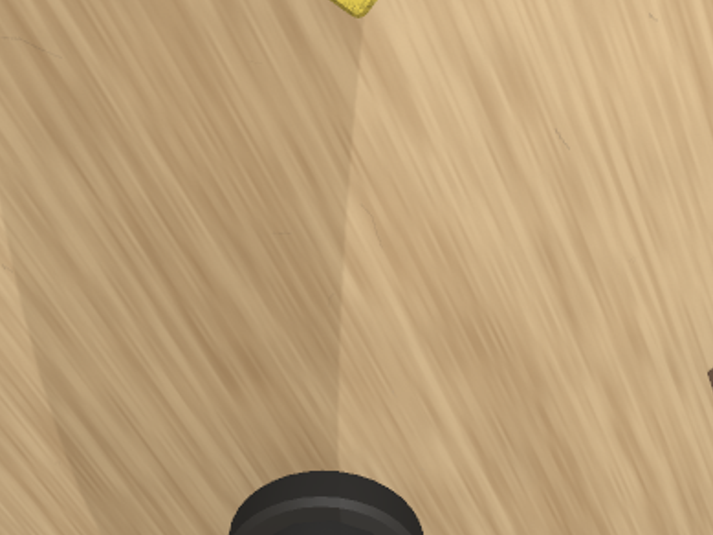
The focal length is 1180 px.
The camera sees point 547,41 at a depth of 41.4cm.
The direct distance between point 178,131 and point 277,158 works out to 3.7cm.
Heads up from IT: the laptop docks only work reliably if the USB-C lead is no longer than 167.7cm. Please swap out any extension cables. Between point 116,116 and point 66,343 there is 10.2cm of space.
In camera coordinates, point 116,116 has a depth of 42.5cm.
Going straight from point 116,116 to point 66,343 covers 10.2cm.
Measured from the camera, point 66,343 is 47.7cm away.
